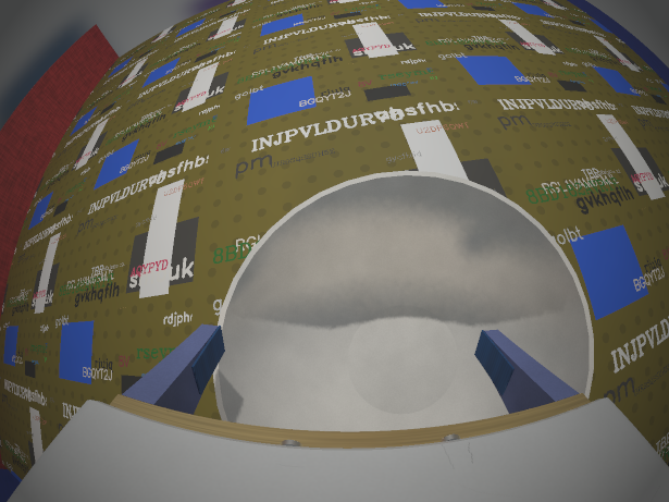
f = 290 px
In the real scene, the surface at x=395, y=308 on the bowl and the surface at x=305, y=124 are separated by 19 cm, point to point.
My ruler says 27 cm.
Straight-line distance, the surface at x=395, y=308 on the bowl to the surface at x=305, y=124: 27 cm.
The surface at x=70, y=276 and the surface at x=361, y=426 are 51 cm apart.
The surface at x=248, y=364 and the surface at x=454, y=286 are 18 cm apart.
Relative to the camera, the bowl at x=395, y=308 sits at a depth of 25 cm.
